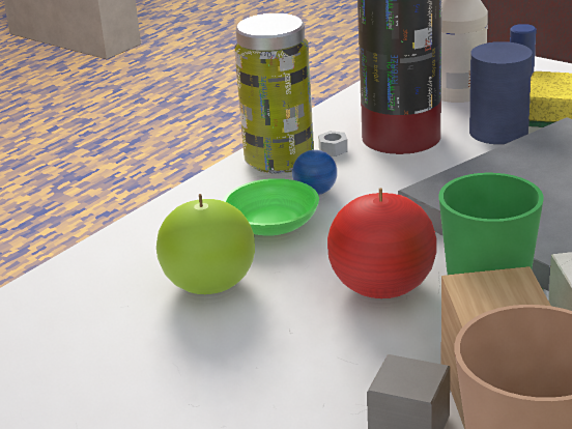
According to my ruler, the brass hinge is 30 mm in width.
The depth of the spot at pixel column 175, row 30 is 3882 mm.
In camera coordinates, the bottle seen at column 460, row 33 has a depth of 1123 mm.
